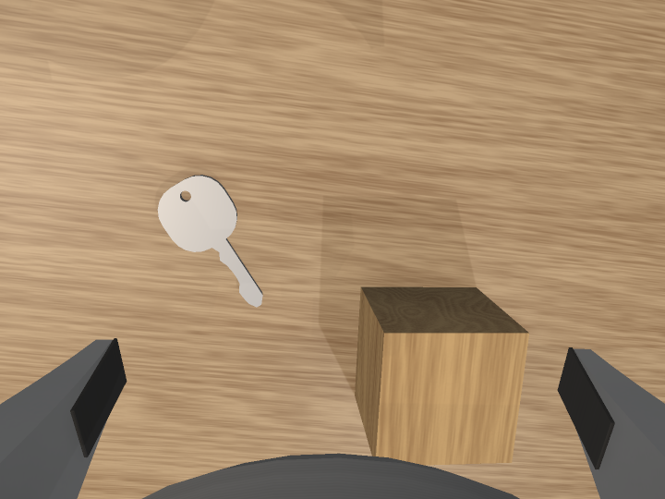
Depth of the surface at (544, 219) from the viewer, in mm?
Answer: Looks like 221 mm.
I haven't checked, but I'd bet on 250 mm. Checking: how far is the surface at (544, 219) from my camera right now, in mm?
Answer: The camera is 221 mm from the surface at (544, 219).
